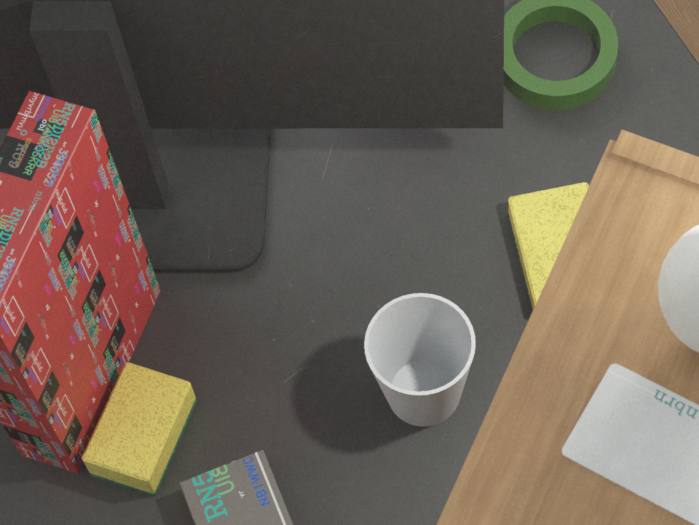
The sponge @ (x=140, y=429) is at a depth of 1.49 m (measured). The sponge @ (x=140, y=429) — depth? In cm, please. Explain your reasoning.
Distance from the camera ≈ 149.0 cm (your figure)
So the depth is 149.0 cm.
